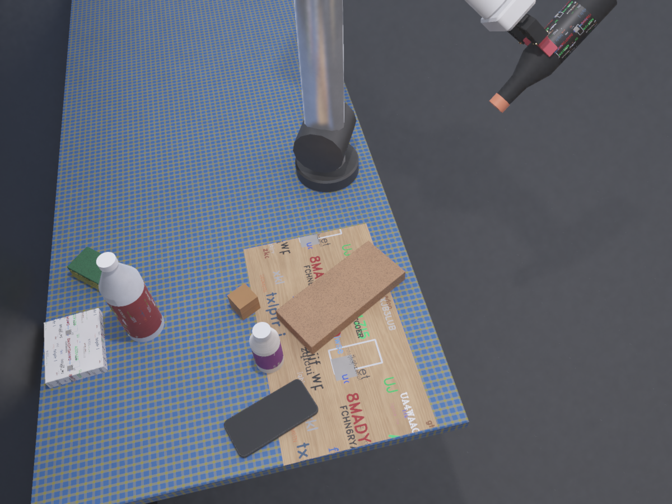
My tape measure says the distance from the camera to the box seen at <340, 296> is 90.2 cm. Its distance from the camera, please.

90.2 cm

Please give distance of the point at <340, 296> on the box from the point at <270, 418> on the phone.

20.8 cm

